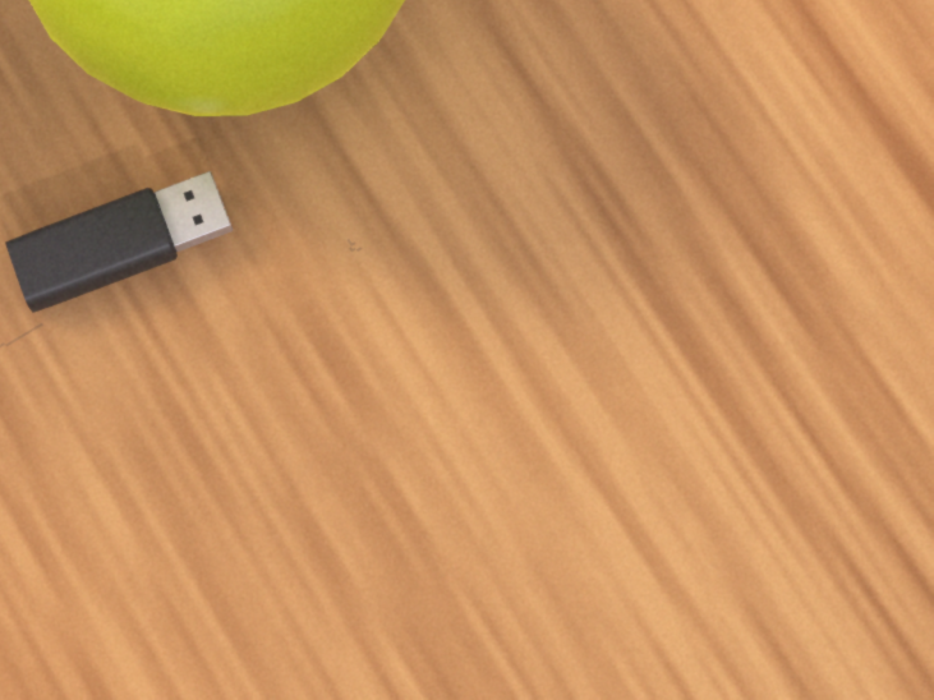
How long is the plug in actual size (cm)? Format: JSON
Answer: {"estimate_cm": 4.3}
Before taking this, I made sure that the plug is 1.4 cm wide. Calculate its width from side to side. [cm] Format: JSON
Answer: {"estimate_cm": 1.4}
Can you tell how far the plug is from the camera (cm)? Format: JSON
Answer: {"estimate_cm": 49.9}
